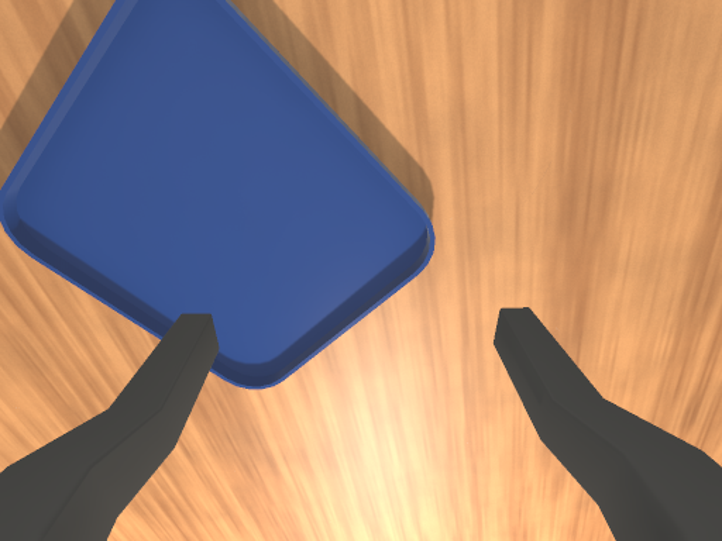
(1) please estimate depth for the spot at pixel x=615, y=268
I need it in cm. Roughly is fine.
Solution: 21 centimeters
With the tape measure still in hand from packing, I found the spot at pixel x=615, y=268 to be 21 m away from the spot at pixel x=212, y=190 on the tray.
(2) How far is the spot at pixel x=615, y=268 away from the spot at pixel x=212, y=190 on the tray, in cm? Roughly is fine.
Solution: I think there's been a mix-up: it looks like 21 centimeters, not 21 m.
